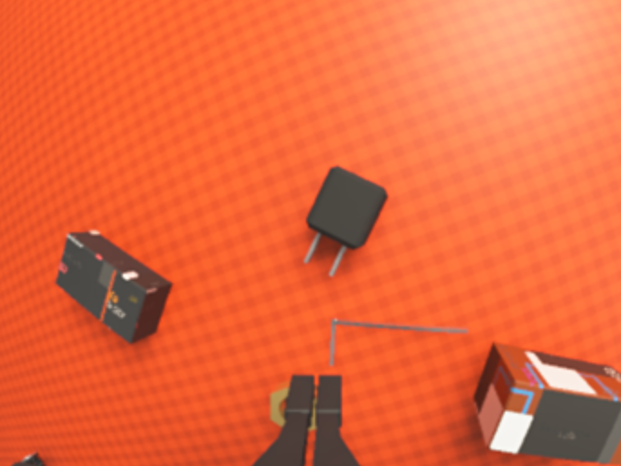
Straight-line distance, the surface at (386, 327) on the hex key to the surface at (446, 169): 7.9 cm.
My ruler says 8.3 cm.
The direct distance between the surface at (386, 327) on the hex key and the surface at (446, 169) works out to 8.3 cm.
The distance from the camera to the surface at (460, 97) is 18.8 cm.
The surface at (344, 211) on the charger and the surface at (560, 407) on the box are 12.4 cm apart.
